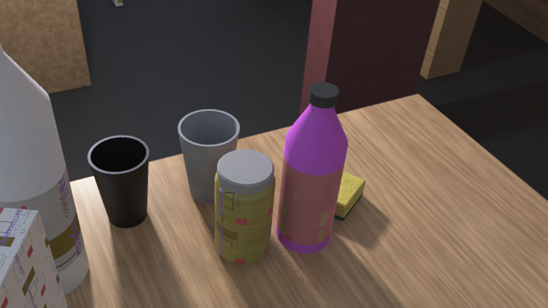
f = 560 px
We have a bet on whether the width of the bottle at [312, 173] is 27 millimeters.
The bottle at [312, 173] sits 604 millimeters from the camera.
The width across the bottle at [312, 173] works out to 66 millimeters.
